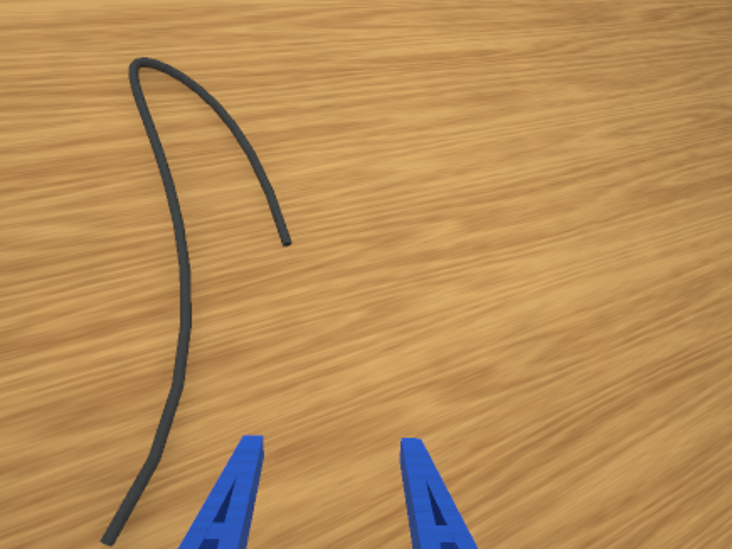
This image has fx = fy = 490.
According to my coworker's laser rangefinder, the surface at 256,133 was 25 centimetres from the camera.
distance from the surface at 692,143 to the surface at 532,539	31.1 centimetres
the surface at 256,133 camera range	25 centimetres
